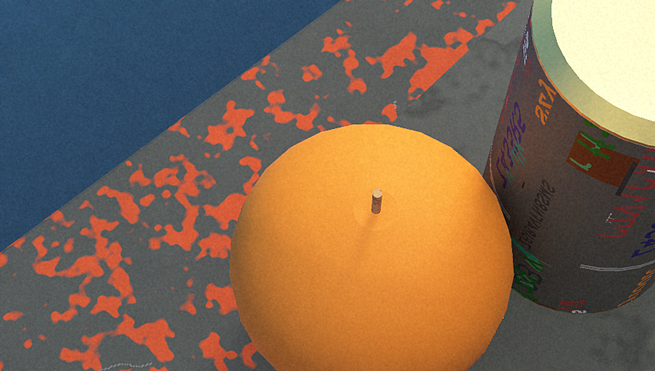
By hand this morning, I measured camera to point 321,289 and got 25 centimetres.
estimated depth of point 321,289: 25 centimetres.
